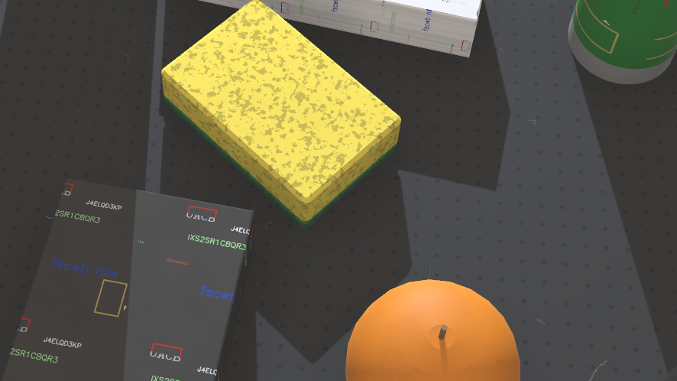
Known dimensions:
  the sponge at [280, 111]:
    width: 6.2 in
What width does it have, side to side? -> 6.2 in.
